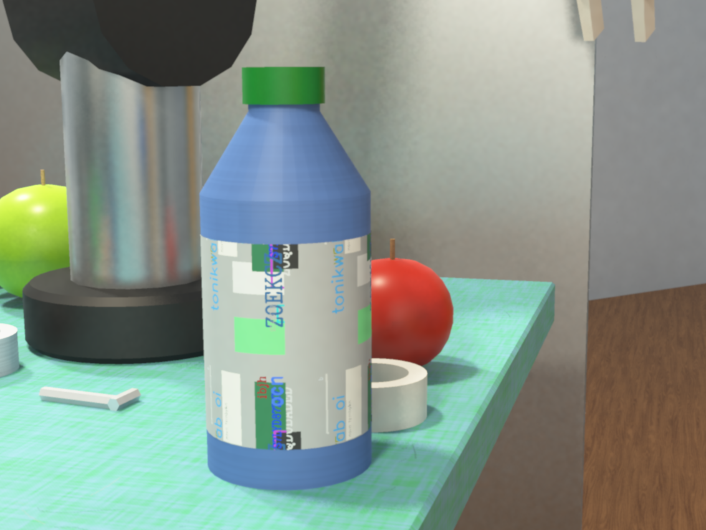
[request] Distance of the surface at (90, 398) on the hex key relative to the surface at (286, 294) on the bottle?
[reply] 15.4 centimeters
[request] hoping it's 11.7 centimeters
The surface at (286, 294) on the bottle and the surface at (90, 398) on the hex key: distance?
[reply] 15.4 centimeters
